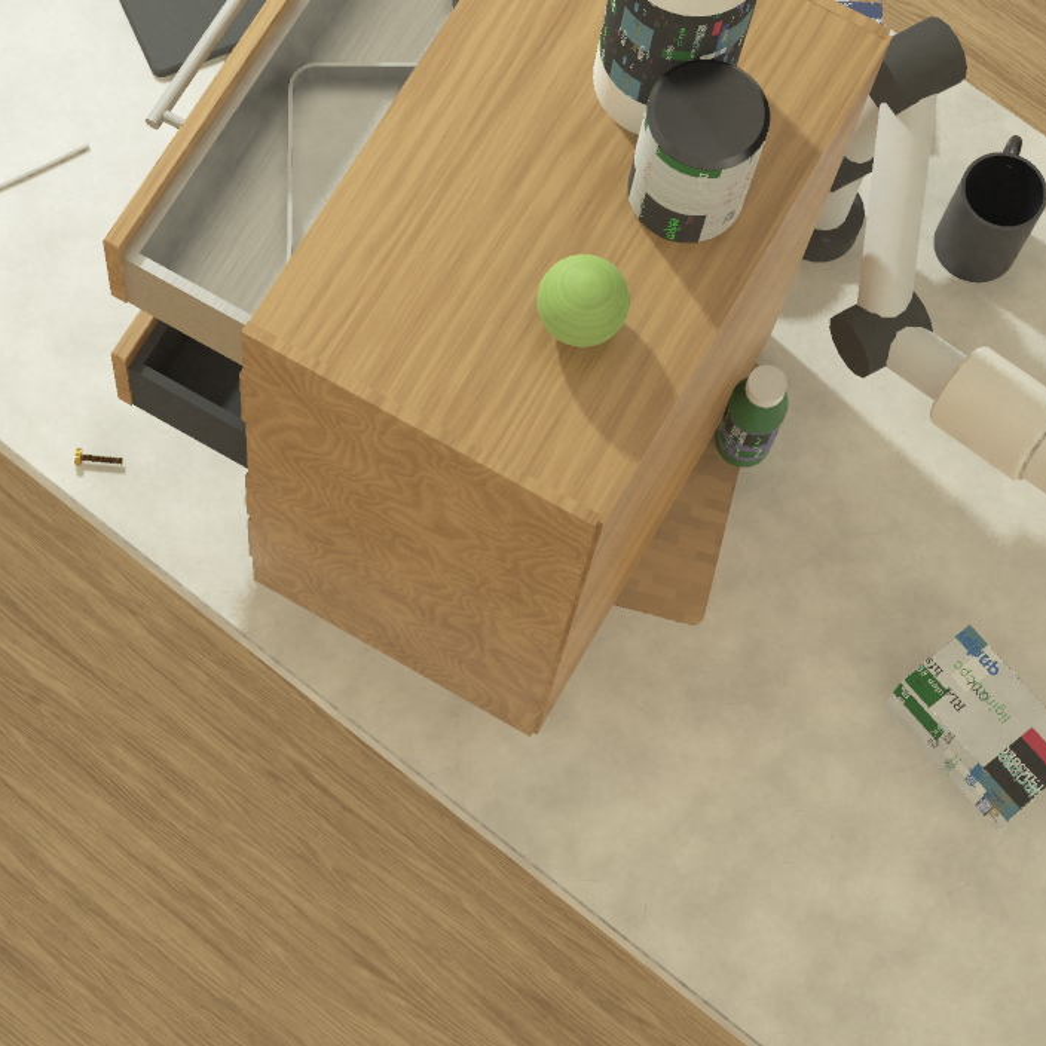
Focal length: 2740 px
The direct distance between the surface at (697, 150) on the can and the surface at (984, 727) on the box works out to 2.1 ft.
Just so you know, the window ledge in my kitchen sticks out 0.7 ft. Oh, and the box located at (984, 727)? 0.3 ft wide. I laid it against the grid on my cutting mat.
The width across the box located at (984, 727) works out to 0.3 ft.
